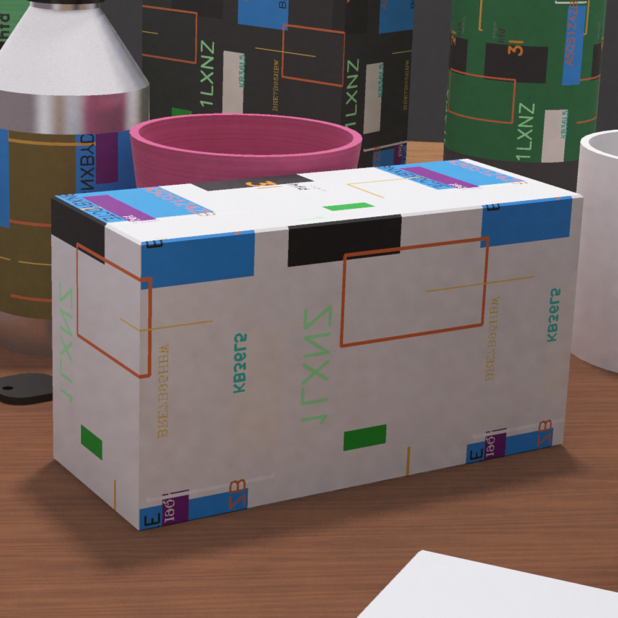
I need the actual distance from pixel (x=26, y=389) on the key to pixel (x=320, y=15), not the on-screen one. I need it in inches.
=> approx 12.7 inches
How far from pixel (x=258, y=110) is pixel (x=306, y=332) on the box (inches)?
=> The distance is about 15.7 inches.
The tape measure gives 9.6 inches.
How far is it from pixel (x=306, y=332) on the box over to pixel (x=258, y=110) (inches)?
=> It's 9.6 inches.
